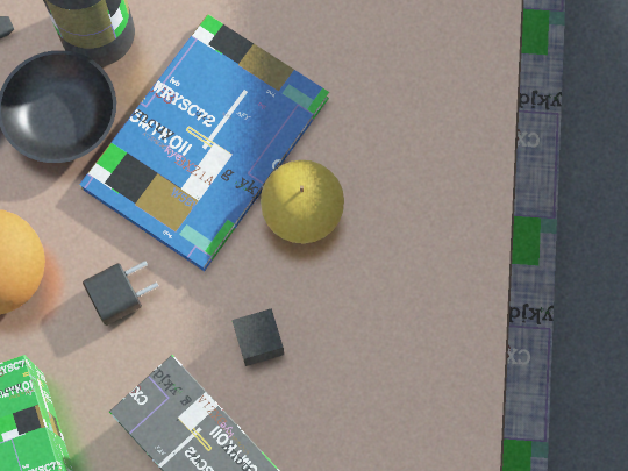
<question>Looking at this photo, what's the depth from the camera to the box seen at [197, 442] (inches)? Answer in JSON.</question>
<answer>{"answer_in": 43.2}</answer>
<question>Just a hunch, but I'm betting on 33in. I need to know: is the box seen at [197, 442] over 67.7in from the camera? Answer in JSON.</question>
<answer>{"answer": false}</answer>
